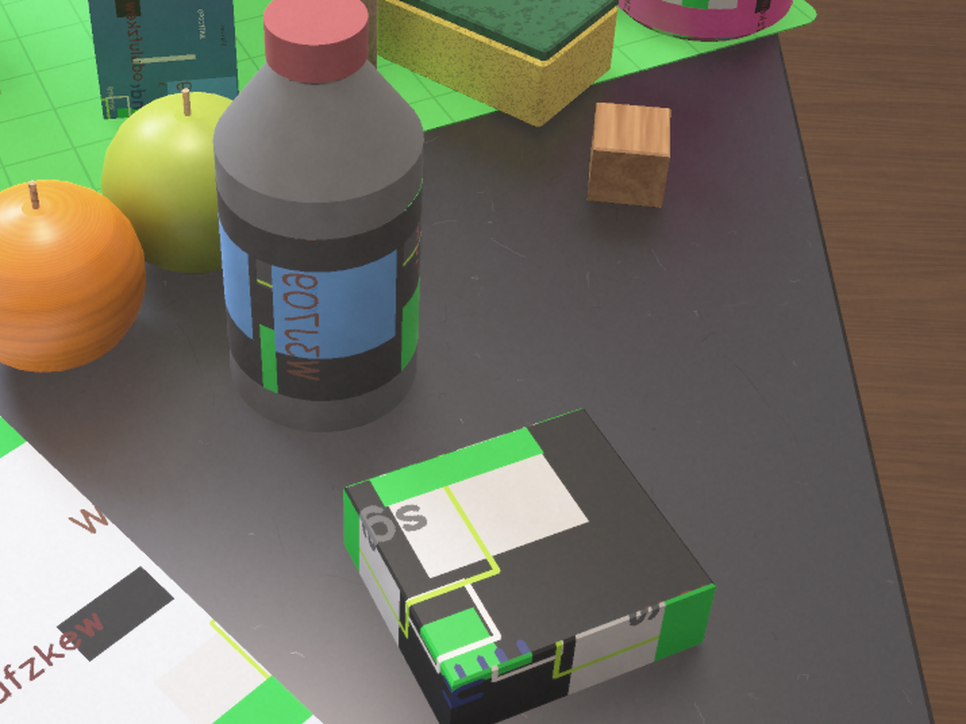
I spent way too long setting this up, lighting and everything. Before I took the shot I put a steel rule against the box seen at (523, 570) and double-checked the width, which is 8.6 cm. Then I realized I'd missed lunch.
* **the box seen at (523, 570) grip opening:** 8.6 cm
